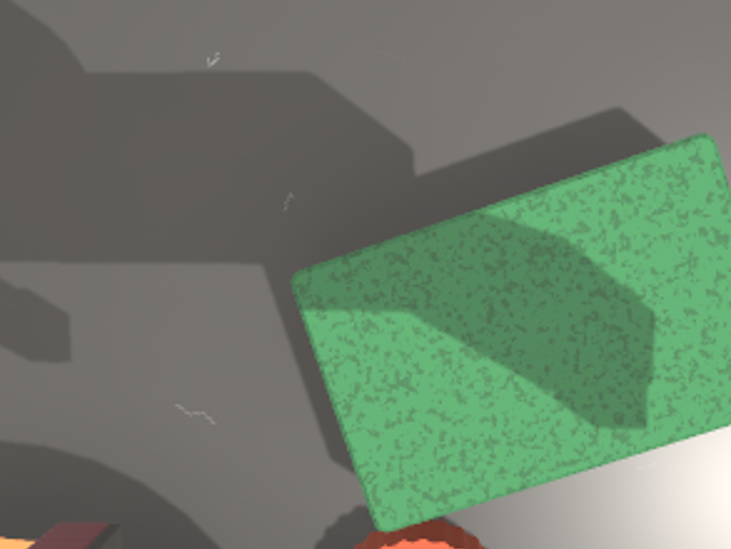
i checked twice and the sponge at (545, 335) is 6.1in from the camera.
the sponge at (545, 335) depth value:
6.1in.
